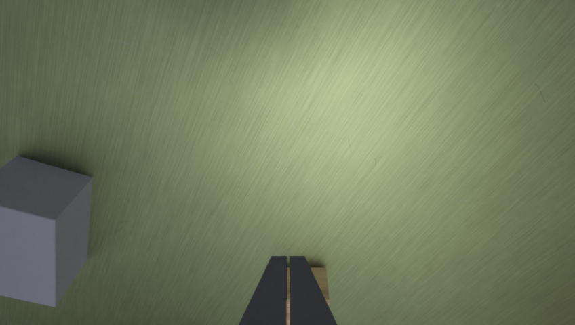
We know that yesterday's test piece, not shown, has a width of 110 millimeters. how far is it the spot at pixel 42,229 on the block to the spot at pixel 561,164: Close to 361 millimeters.
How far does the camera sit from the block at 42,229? Around 222 millimeters.
